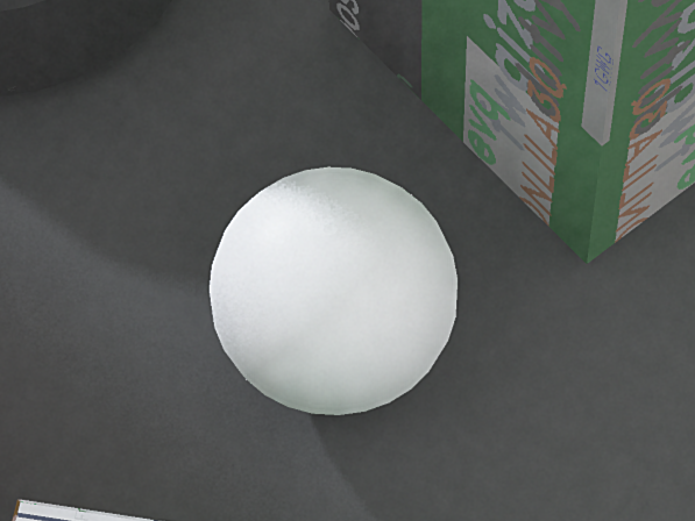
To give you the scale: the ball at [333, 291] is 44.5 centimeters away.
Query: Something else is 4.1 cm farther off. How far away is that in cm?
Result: 48.6 cm
